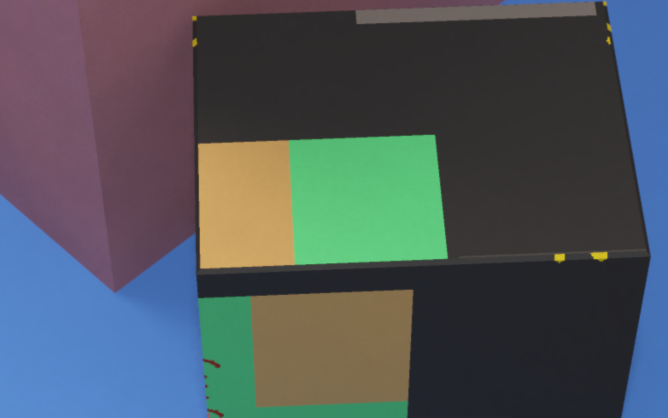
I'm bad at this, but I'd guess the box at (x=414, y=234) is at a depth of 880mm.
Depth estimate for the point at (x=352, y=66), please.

Its depth is about 430mm.

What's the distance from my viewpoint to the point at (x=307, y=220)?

I'd estimate 406mm.

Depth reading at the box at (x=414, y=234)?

The camera is 404mm from the box at (x=414, y=234).

